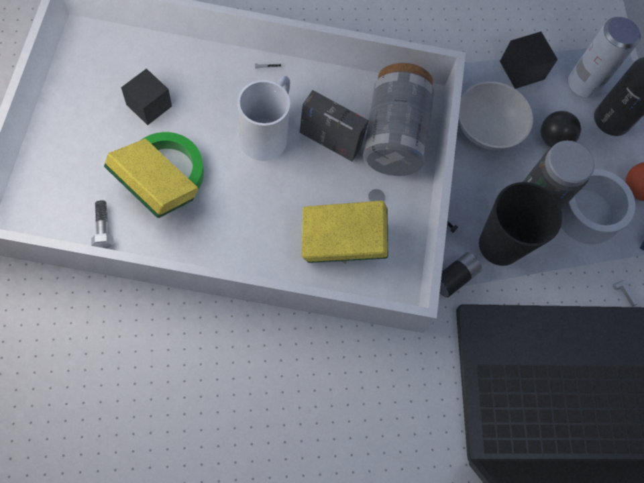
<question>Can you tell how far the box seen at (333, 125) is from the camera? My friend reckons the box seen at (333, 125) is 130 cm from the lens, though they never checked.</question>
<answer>Approximately 99.4 cm</answer>
